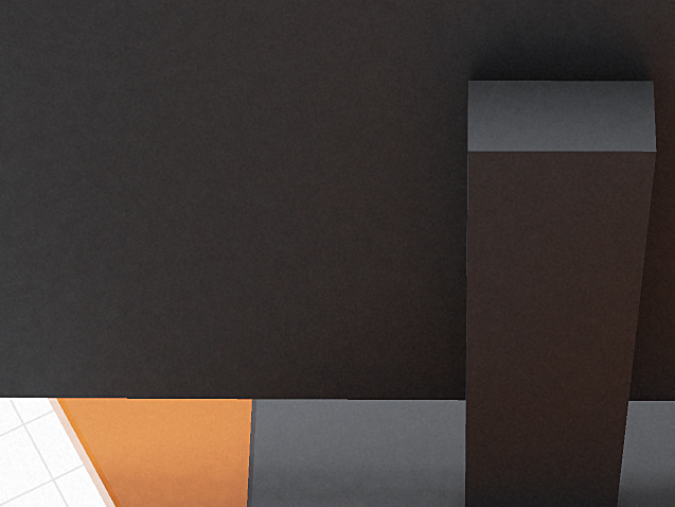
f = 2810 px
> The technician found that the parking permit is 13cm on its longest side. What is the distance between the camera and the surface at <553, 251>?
approximately 86.9cm
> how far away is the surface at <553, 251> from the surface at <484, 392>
approximately 9.4cm
